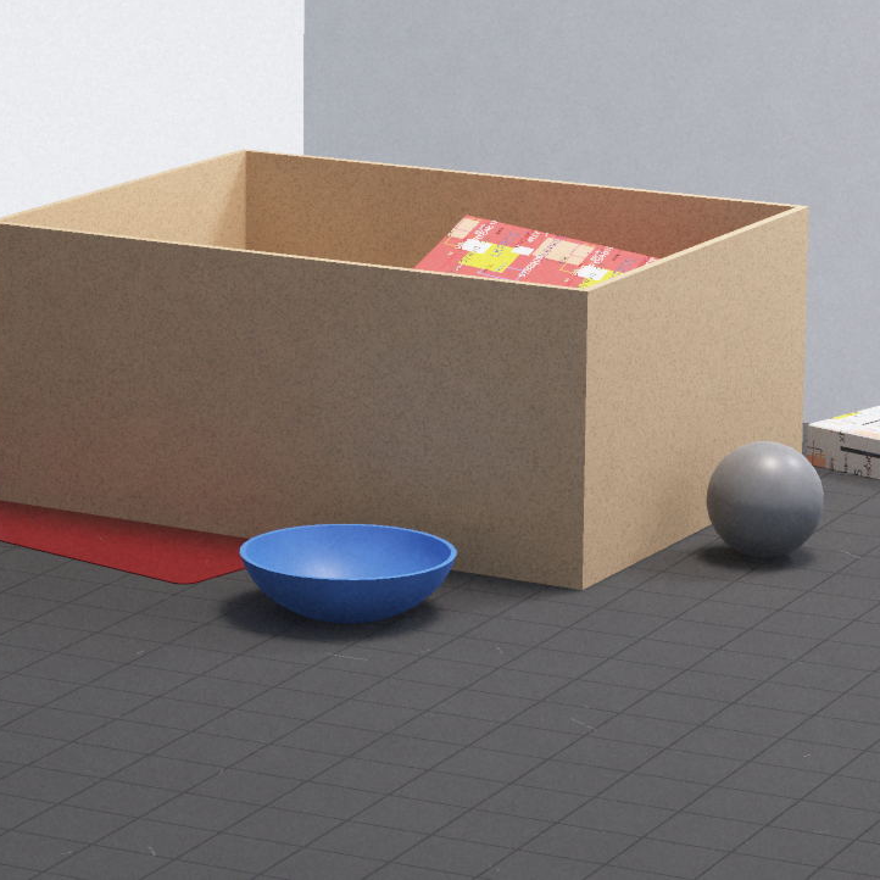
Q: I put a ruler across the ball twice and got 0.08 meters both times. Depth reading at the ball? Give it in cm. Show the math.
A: True size = 8.0 cm (your figure)
Endpoints: (707, 499), (822, 499)
Size in pixels = 822 - 707 = 115 px
Focal length ≈ 4390 px
Depth = focal length * true size / size in pixels = 4390 * 8.0 / 115 = 305.4 cm
